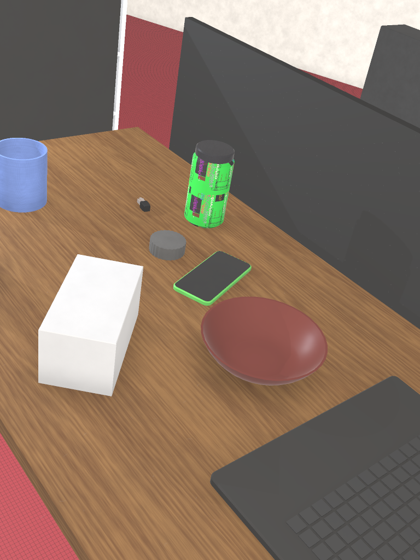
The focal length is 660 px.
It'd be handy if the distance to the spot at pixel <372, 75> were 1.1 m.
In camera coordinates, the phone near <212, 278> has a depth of 1.03 m.
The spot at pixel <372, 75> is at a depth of 3.79 m.
